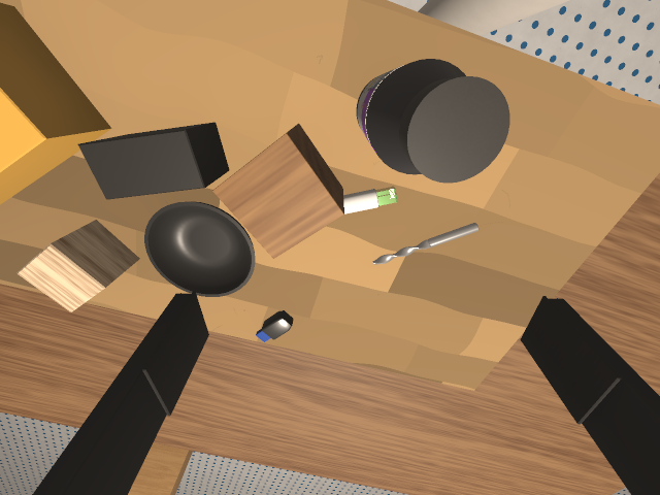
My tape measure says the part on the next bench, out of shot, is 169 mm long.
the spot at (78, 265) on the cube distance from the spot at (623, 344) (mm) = 533
